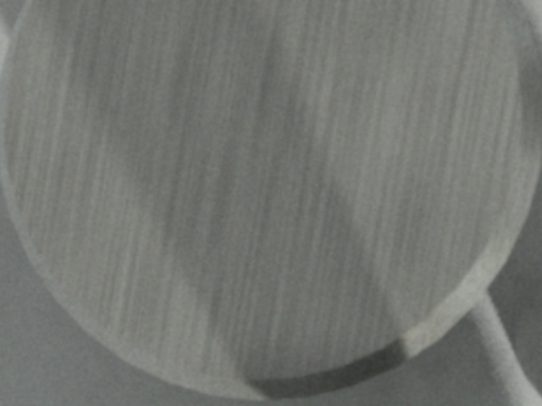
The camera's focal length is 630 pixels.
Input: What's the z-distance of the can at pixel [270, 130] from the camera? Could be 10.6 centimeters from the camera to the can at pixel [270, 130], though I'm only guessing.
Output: 9.2 centimeters
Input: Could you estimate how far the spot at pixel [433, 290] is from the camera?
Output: 8.6 centimeters
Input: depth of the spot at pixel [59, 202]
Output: 9.9 centimeters
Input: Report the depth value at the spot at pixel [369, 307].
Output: 8.8 centimeters
